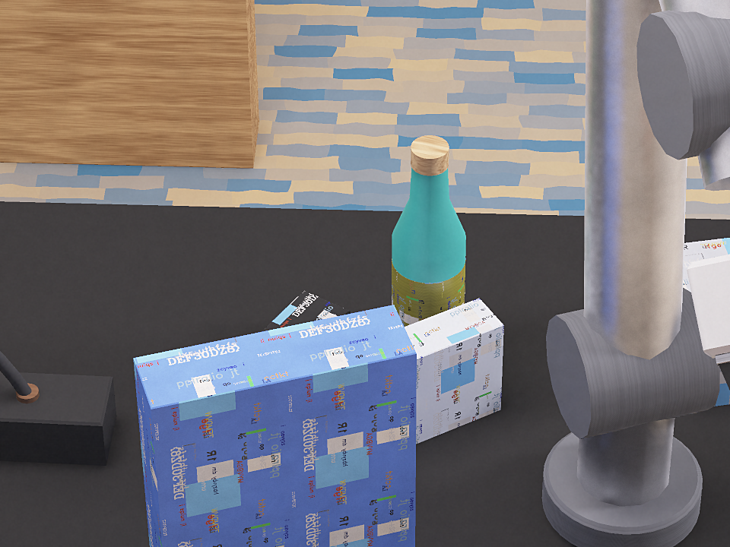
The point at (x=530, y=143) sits 3.52m from the camera.
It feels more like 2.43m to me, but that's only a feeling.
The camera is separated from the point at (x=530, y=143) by 3.52m.
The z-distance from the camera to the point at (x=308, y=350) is 1.82m.
